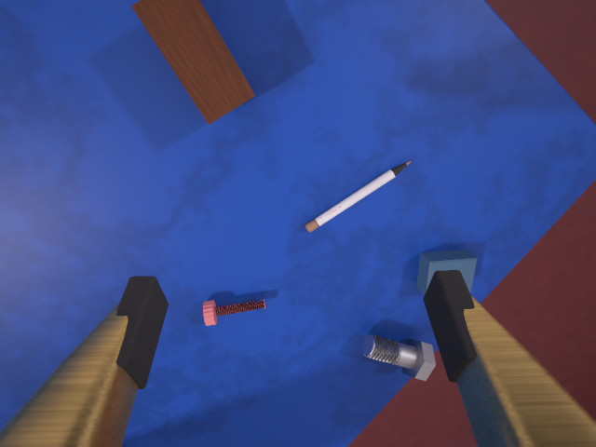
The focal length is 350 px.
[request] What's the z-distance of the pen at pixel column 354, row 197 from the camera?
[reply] roughly 0.268 m
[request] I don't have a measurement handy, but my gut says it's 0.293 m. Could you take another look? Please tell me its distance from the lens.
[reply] roughly 0.268 m
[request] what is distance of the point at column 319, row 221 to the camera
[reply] roughly 0.271 m
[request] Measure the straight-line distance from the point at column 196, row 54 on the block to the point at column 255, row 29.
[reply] roughly 0.06 m
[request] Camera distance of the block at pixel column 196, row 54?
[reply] roughly 0.187 m
